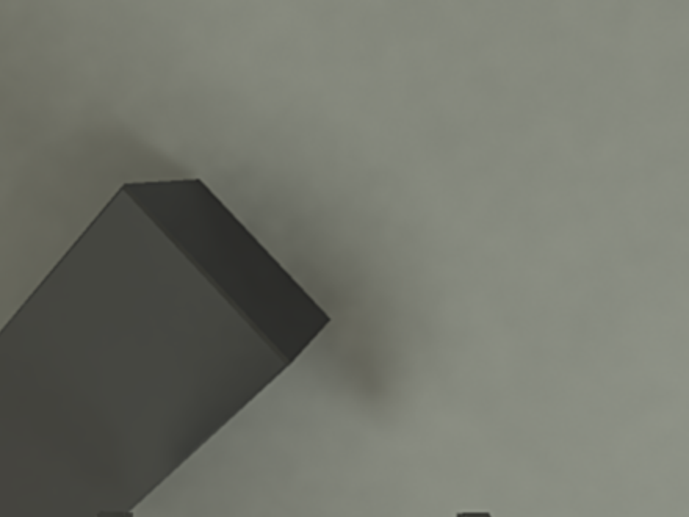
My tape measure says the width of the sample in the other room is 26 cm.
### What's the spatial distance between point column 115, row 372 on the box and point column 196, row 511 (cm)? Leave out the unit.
6.9

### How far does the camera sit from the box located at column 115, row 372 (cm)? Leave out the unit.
13.5

